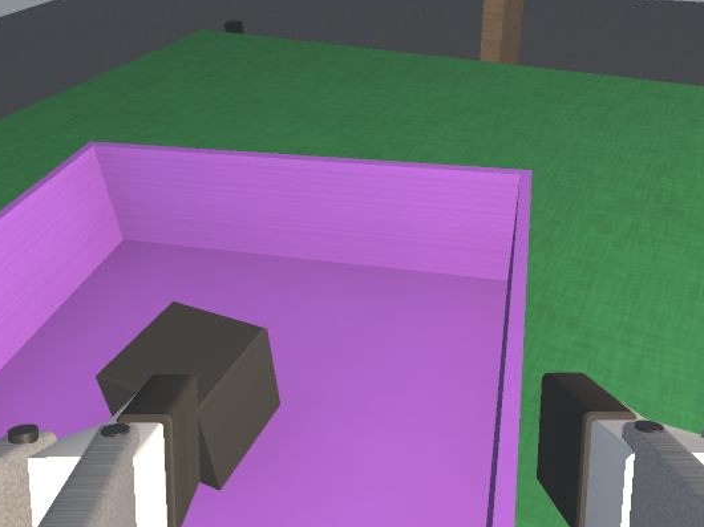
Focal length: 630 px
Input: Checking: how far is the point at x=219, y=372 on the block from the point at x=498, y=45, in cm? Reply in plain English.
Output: Roughly 278.5 centimeters in a straight line.
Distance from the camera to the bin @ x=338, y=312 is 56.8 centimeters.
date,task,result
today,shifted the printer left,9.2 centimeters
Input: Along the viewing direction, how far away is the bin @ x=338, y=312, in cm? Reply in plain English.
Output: It's 56.8 centimeters, as stated.
